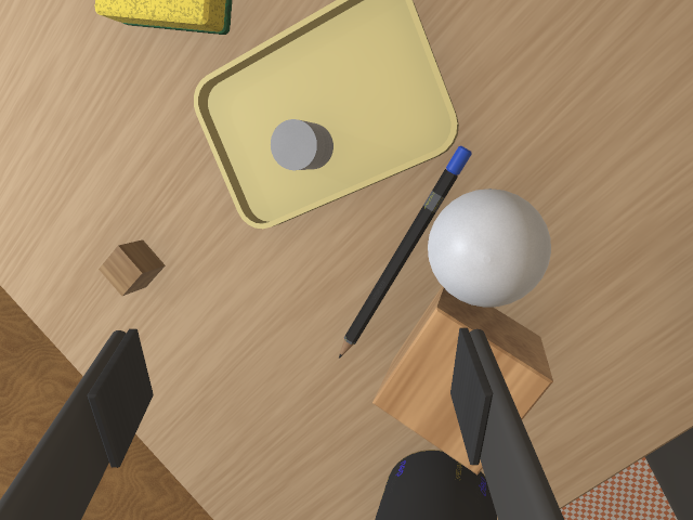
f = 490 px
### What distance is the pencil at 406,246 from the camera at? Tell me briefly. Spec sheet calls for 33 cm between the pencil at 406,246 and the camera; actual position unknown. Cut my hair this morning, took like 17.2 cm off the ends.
The scene depth at the pencil at 406,246 is 26.8 cm.

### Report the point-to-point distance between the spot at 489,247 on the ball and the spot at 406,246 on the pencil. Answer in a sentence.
The direct distance between the spot at 489,247 on the ball and the spot at 406,246 on the pencil works out to 6.6 cm.

